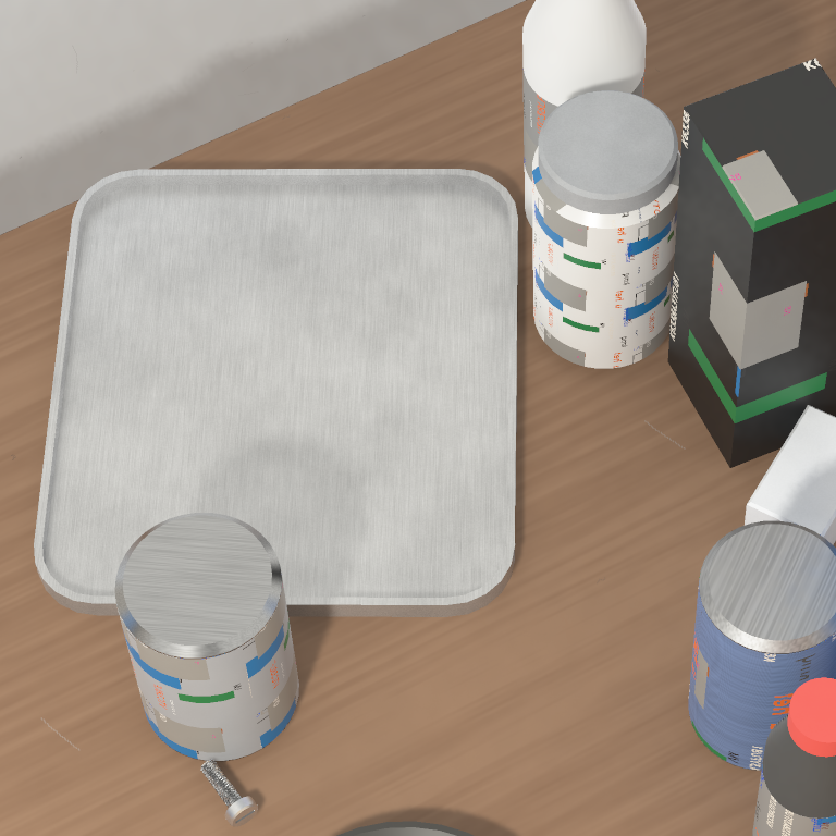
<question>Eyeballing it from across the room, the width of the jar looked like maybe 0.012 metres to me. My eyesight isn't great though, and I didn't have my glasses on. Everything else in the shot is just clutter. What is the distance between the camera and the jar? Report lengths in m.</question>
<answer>Estimated at 1.318 metres.</answer>
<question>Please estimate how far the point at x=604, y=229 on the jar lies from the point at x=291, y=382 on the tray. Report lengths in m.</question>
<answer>About 0.197 metres.</answer>
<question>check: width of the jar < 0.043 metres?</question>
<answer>no</answer>
